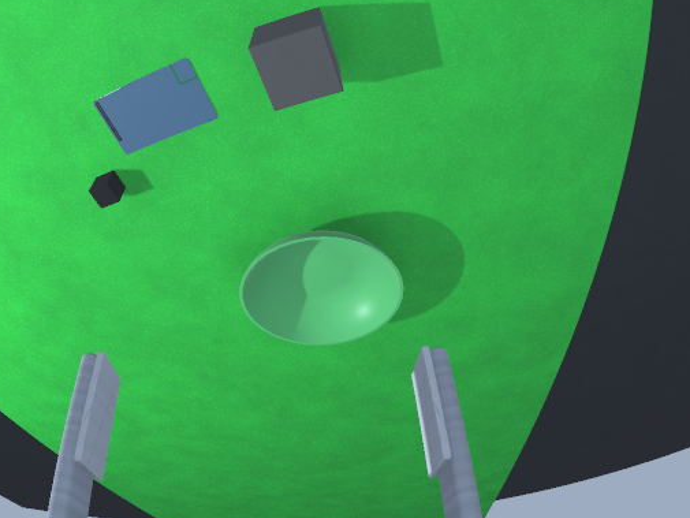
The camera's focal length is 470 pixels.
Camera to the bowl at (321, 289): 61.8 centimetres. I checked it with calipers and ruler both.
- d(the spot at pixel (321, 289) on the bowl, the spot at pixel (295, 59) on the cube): 33.4 centimetres
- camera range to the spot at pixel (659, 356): 300.7 centimetres
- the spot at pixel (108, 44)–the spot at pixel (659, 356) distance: 381.8 centimetres
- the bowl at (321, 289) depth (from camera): 61.8 centimetres
